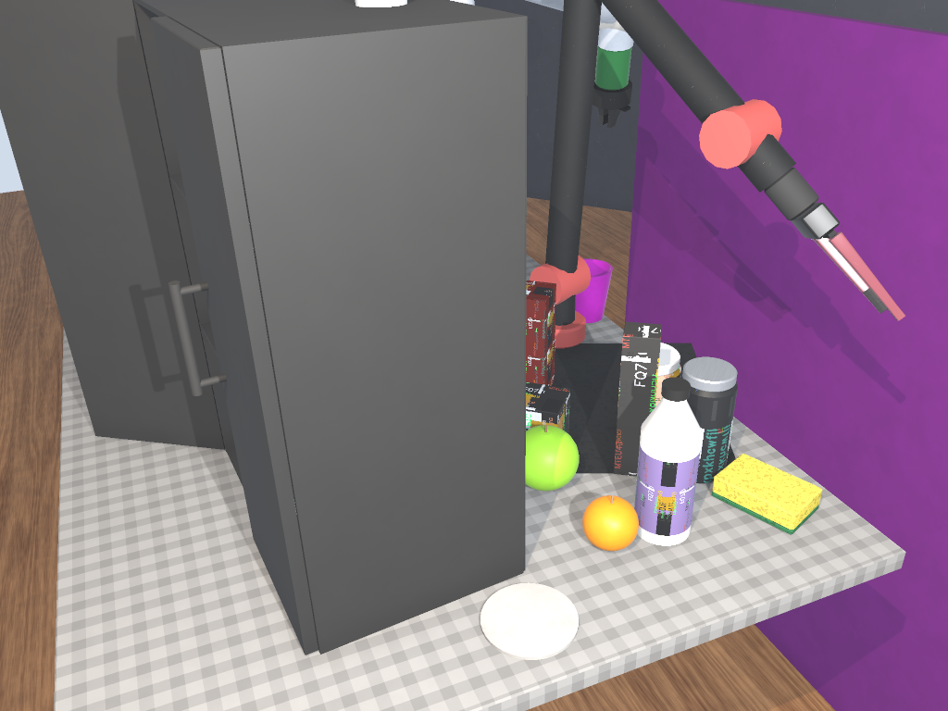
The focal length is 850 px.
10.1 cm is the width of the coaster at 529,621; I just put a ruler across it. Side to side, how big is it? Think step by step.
Physical span = 10.1 cm (your figure)
So the width is 10.1 cm.
